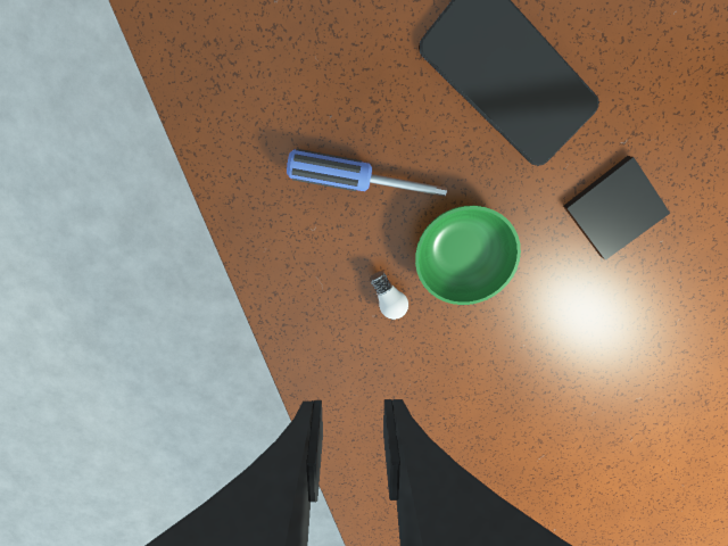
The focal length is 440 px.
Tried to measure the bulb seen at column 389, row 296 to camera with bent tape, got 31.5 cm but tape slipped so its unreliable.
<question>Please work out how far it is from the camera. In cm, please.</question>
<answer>41.8 cm</answer>
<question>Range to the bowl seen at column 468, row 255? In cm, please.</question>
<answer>42.5 cm</answer>
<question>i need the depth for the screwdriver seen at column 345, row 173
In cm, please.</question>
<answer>37.3 cm</answer>
